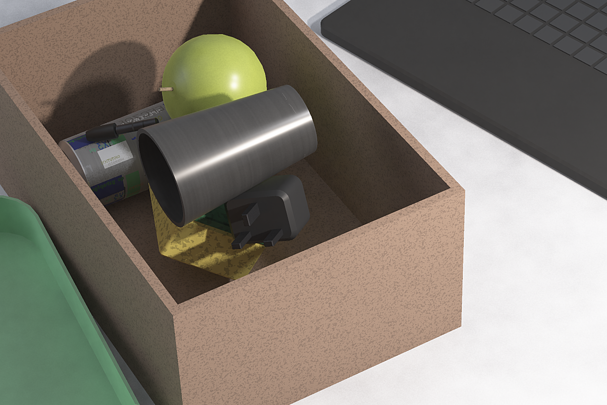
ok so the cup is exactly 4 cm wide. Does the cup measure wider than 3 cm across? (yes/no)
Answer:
yes
